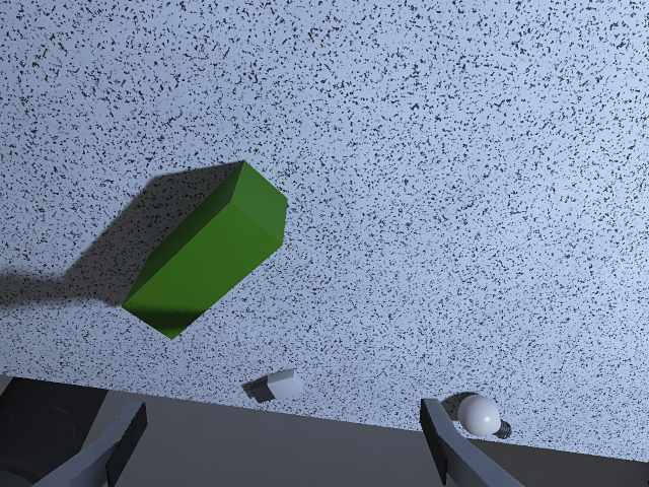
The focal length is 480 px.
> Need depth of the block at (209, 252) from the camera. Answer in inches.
10
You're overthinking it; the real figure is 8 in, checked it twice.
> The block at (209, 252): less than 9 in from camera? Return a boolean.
True
